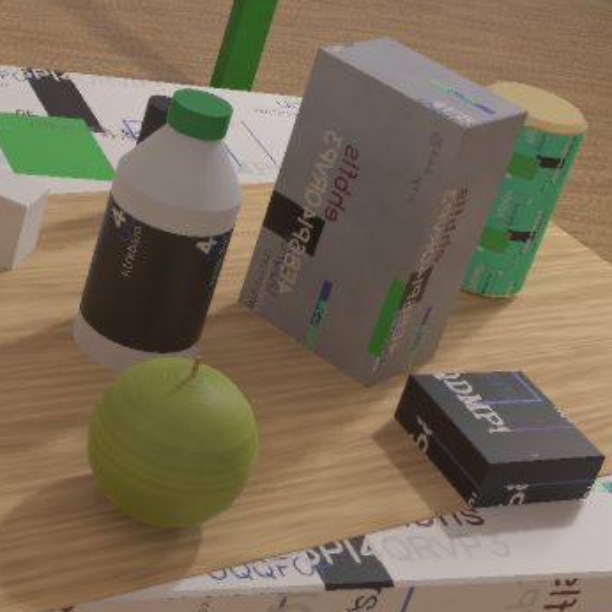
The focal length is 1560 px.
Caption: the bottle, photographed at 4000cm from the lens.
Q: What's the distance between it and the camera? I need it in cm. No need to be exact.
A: Roughly 75cm. The 4000cm figure must have the wrong number or unit.
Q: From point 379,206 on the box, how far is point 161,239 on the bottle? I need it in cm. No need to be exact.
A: 13cm
